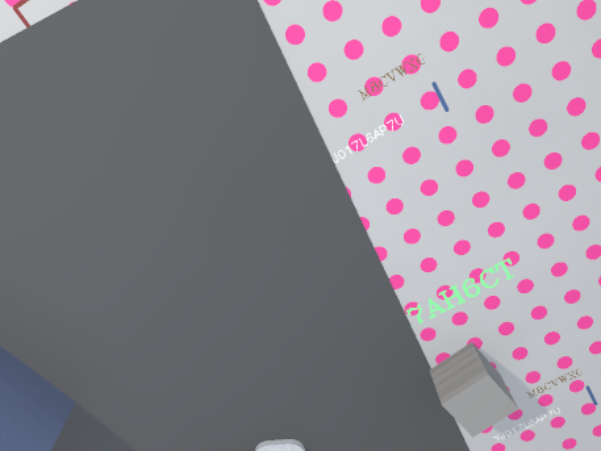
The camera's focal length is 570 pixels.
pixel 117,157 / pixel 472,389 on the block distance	16.6 cm
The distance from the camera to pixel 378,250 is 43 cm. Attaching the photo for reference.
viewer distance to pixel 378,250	43 cm
